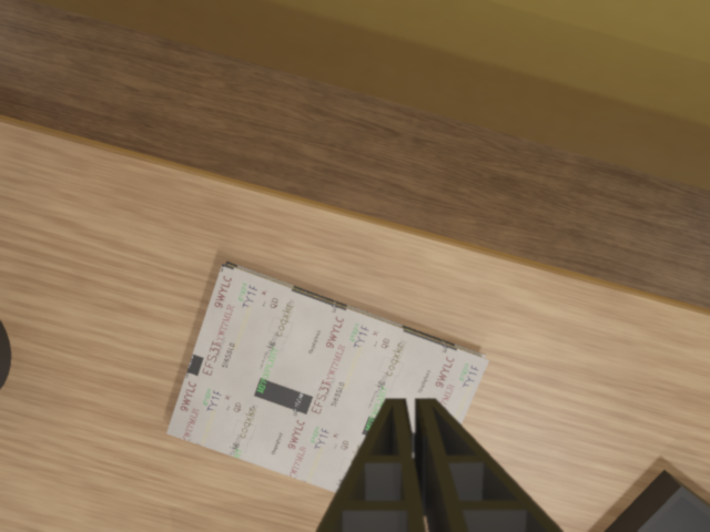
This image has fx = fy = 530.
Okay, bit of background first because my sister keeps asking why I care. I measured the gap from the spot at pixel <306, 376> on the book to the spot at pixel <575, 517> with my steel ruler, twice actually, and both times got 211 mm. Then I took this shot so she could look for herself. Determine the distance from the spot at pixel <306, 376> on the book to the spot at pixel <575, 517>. From what you told me, 211 mm.
